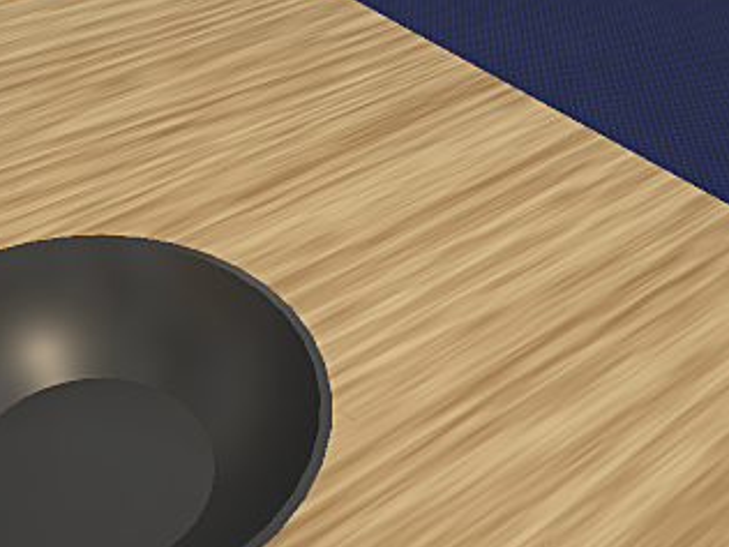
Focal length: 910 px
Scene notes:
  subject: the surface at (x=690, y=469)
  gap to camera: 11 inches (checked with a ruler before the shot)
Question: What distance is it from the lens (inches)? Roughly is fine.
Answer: 11

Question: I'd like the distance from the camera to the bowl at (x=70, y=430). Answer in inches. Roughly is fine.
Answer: 10

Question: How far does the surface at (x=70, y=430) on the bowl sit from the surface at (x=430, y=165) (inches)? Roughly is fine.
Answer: 8

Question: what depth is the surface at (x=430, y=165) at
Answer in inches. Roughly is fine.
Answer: 15

